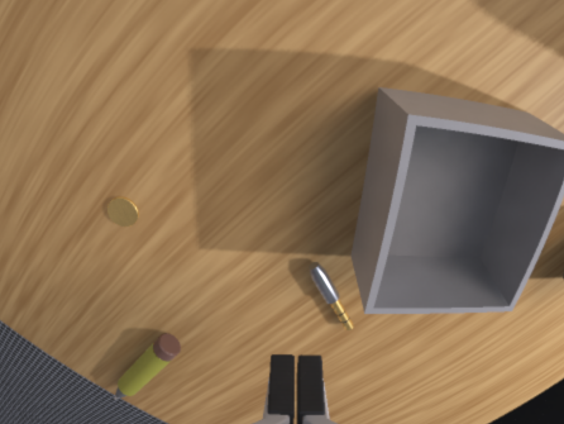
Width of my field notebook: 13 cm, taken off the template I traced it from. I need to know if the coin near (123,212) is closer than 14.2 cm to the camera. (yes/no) No.
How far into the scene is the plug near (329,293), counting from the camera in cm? 22.5
